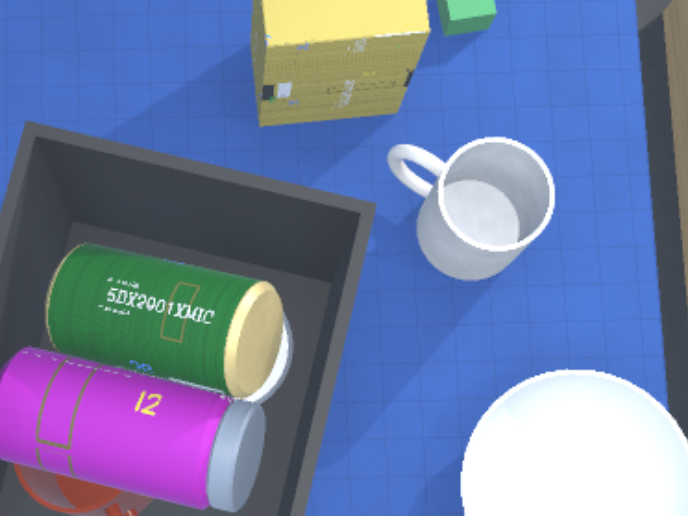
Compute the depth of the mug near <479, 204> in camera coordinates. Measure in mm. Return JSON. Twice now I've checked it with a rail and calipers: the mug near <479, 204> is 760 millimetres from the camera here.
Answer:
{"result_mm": 760}
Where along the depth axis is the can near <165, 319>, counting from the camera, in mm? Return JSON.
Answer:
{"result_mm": 576}
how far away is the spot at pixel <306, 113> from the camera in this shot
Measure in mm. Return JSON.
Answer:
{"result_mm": 748}
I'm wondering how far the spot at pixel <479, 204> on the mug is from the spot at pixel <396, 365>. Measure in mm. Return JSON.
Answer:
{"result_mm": 92}
